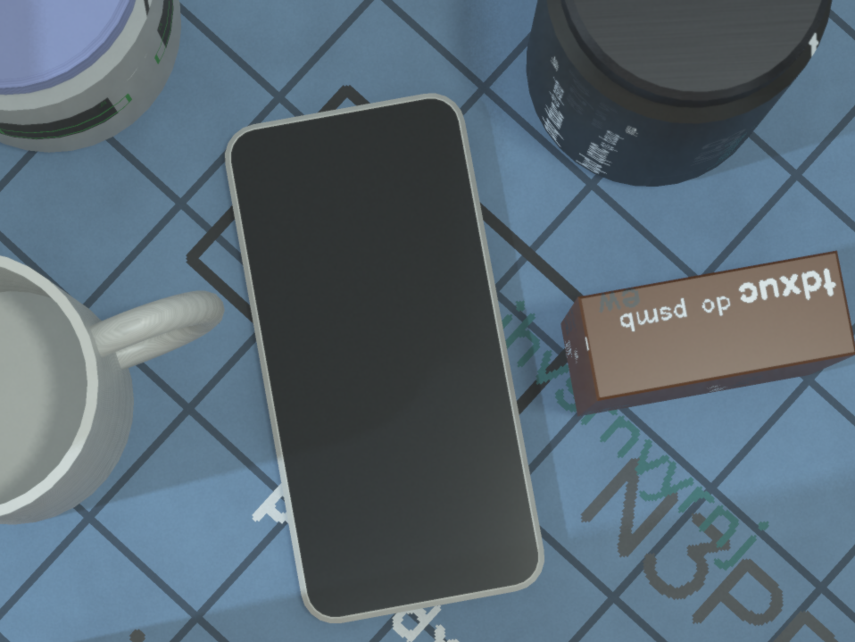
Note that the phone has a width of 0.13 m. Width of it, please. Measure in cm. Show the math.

Real size ≈ 13.0 cm (from the question)
No estimate is needed, so the answer is 13.0 cm.
